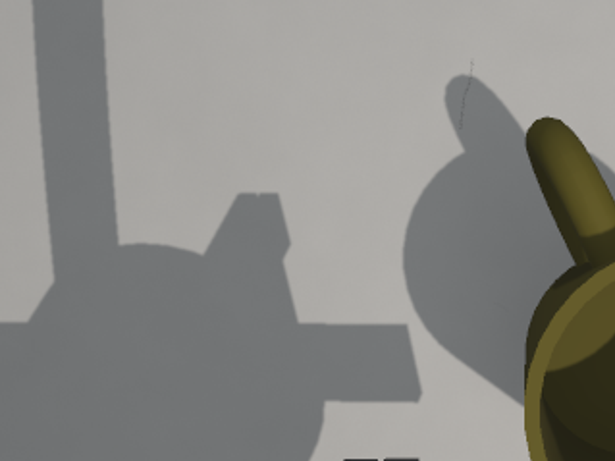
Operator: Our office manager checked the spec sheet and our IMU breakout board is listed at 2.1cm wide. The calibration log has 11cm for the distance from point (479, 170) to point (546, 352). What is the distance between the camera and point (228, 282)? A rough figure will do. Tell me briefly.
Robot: It's 27cm away.
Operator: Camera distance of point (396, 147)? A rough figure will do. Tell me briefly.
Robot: 26cm.
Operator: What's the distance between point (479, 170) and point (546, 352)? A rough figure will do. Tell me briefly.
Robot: That's given as 11cm.
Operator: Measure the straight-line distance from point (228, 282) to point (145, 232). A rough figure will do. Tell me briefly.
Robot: I get 3cm.
